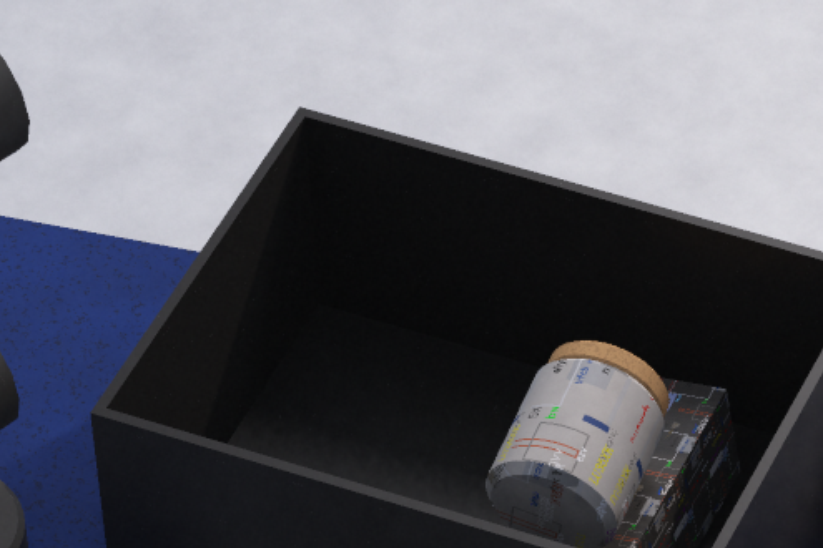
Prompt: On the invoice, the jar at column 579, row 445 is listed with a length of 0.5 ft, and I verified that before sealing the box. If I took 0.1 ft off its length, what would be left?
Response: 0.4 ft.

